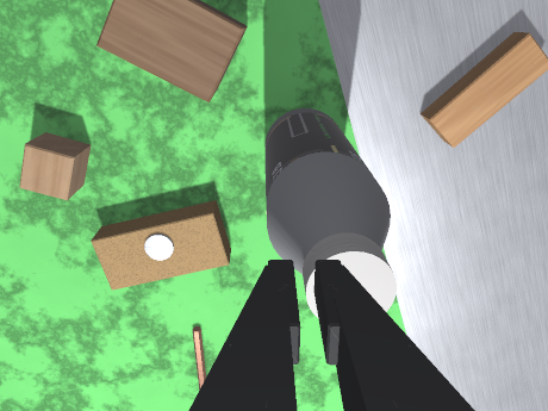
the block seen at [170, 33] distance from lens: 22.2 cm
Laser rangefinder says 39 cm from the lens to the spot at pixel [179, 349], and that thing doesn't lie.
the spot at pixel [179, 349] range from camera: 39 cm
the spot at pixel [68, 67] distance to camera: 29.3 cm
